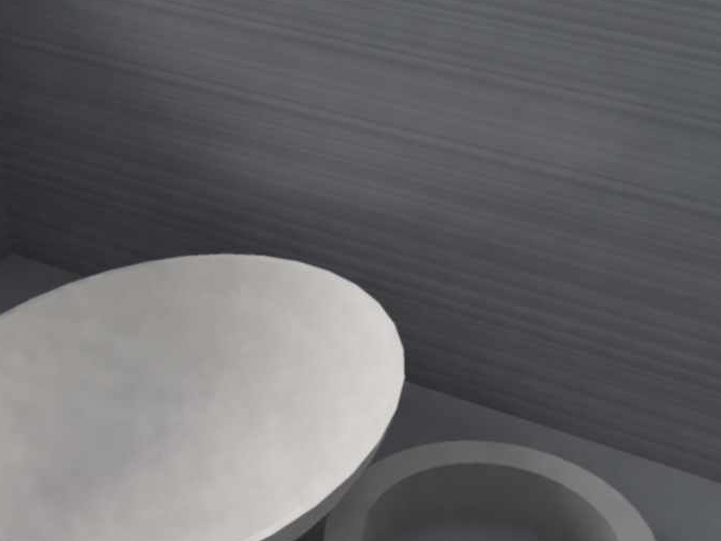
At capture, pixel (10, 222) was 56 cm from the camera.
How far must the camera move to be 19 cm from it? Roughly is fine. 37 cm
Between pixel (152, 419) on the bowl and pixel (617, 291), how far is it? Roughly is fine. 16 cm
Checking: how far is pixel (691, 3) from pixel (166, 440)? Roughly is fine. 21 cm
